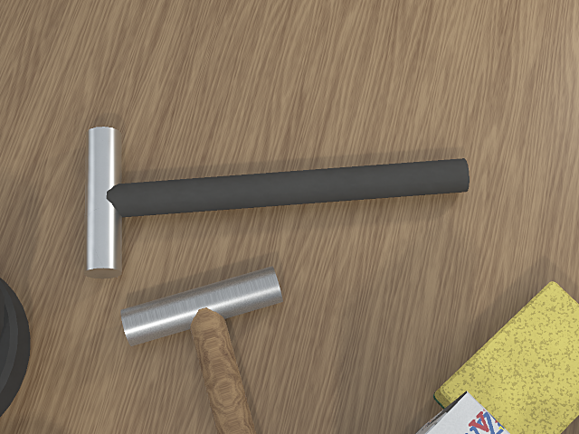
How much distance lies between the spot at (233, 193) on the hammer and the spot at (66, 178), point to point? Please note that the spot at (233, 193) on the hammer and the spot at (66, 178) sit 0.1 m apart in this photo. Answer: 0.1 m
